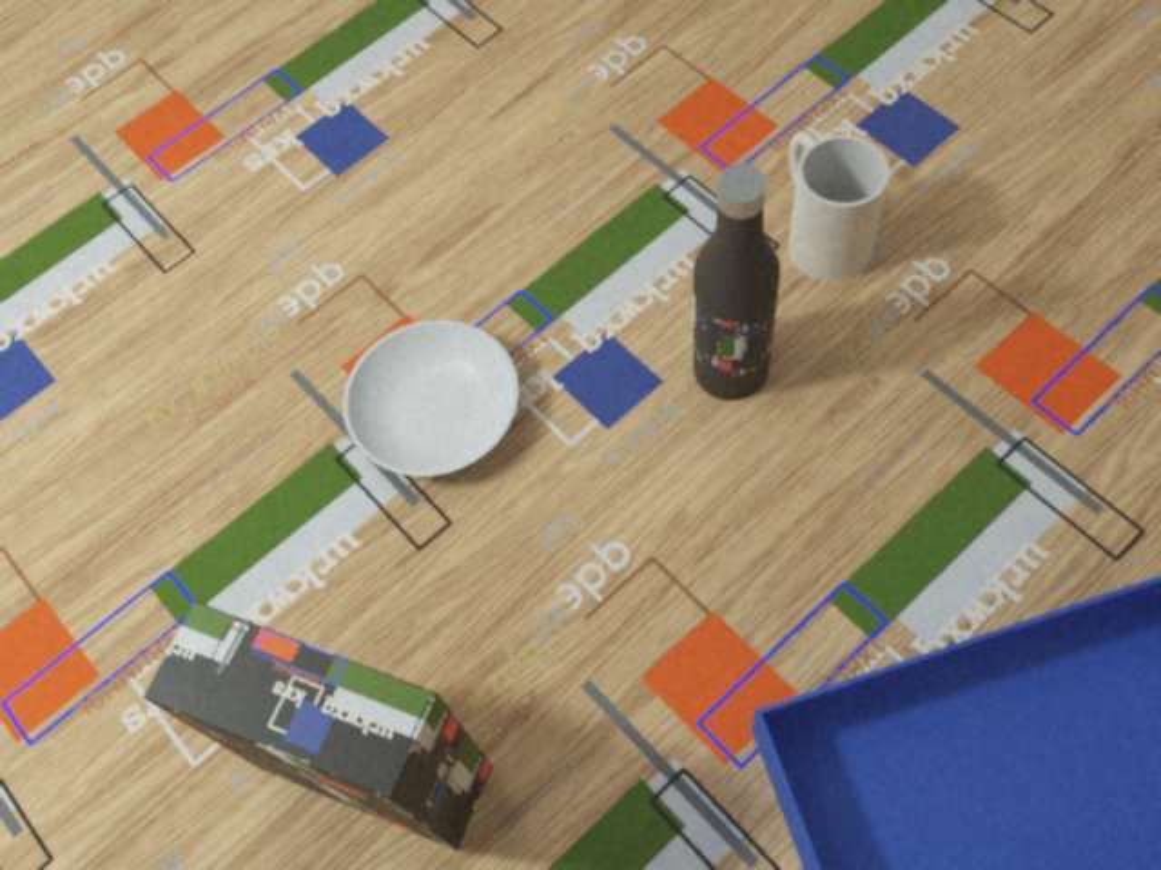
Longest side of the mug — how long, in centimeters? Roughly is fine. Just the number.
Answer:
11
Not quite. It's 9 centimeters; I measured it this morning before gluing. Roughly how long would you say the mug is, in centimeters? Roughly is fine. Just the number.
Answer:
9
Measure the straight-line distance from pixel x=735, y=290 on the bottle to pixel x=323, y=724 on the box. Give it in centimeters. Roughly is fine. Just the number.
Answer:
30
